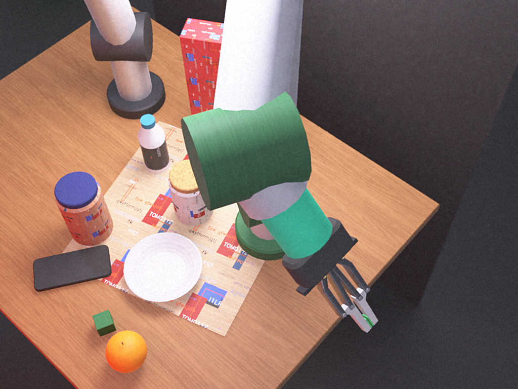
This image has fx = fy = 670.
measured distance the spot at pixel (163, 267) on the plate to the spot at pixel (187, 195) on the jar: 16 cm
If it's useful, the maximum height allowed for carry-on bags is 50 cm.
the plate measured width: 15 cm
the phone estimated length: 15 cm
